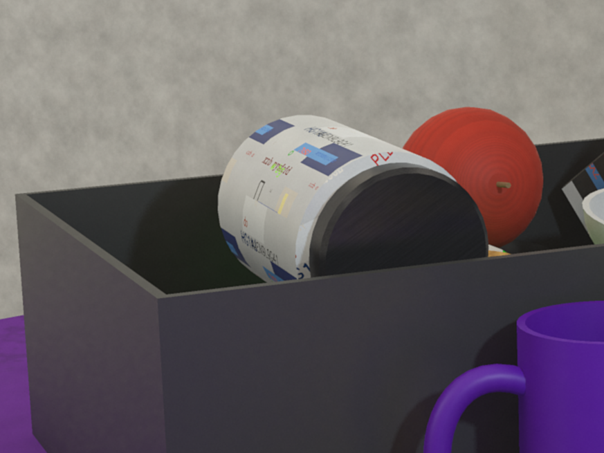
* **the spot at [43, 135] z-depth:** 4024 millimetres
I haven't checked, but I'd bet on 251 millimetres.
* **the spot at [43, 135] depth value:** 4024 millimetres
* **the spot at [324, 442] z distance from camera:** 672 millimetres
